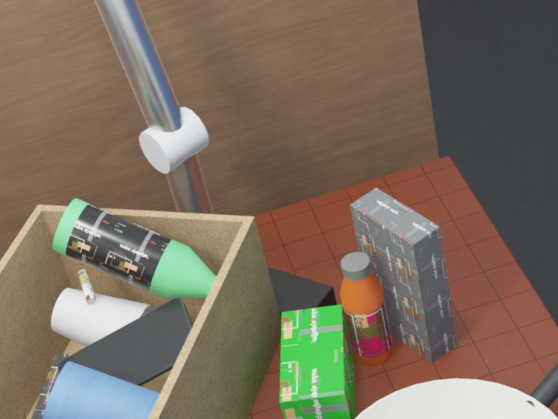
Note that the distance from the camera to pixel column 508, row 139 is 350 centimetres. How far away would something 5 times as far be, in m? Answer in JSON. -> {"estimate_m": 17.5}
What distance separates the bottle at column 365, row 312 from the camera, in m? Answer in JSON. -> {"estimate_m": 1.56}
